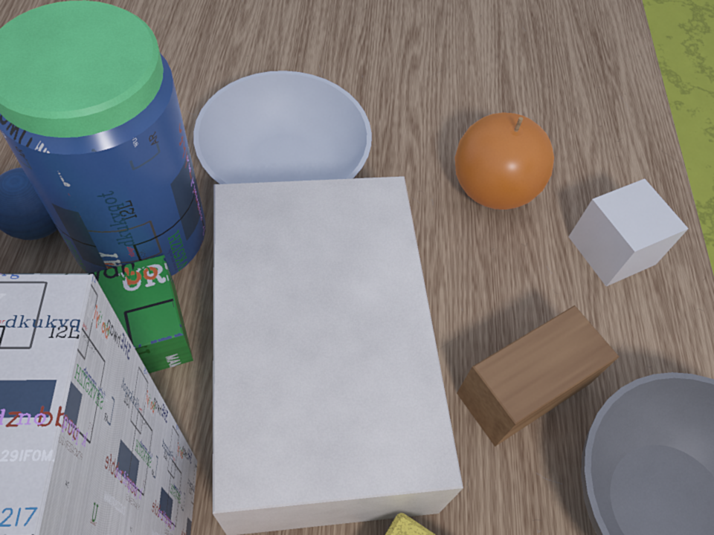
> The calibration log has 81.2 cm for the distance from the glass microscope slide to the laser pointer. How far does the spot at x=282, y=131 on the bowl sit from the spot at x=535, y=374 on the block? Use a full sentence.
Taking depth into account, the spot at x=535, y=374 on the block and the spot at x=282, y=131 on the bowl are 23.8 cm apart.
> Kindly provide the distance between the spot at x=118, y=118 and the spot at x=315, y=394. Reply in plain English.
Straight-line distance, the spot at x=118, y=118 to the spot at x=315, y=394: 14.7 cm.
